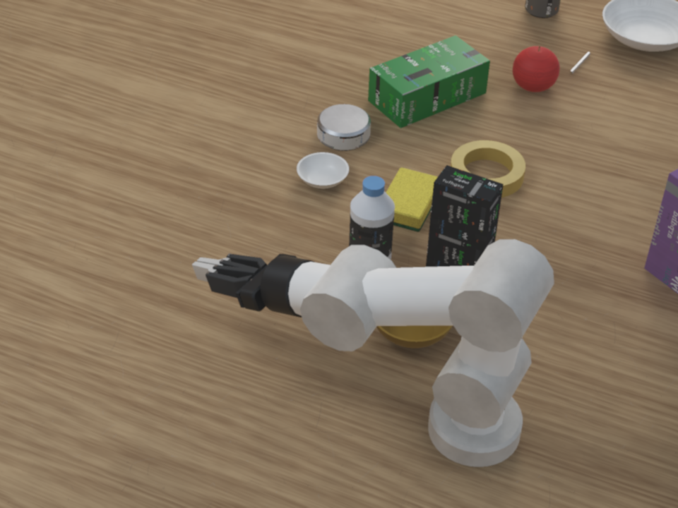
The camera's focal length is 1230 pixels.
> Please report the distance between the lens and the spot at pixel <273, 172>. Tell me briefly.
The camera is 1.9 meters from the spot at pixel <273, 172>.
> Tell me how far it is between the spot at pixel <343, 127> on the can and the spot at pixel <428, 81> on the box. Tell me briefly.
approx 0.16 meters
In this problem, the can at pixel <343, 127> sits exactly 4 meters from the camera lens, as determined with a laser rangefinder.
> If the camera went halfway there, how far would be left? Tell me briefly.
That comes to 2 meters.
